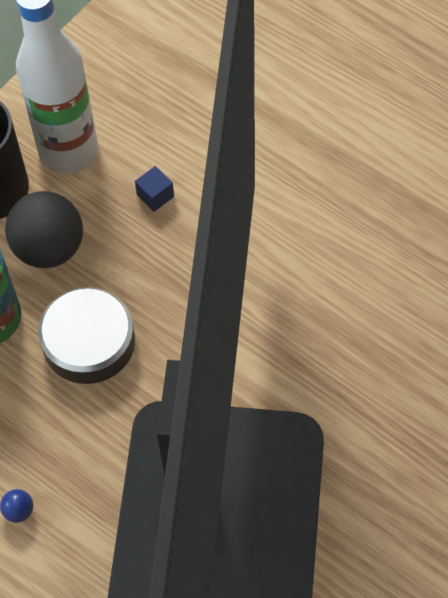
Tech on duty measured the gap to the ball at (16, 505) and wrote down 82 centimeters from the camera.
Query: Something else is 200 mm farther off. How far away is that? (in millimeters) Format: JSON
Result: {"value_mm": 1020}
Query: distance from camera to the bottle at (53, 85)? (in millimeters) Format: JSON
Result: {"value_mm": 863}
